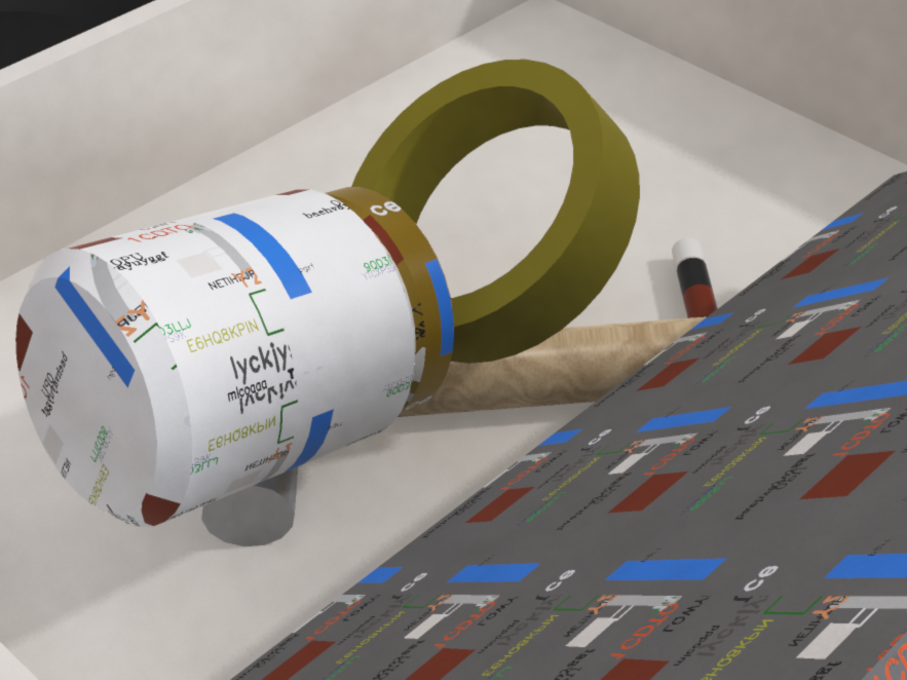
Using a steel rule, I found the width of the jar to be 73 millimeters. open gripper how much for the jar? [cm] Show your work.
Physical size = 7.3 cm (from the question)
No estimate is needed, so the answer is 7.3 cm.
